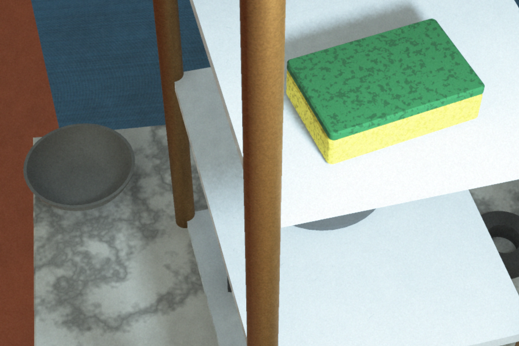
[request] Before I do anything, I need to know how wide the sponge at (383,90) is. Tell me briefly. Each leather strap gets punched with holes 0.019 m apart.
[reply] Approximately 0.063 m.
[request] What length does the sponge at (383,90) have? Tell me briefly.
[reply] 0.095 m or so.
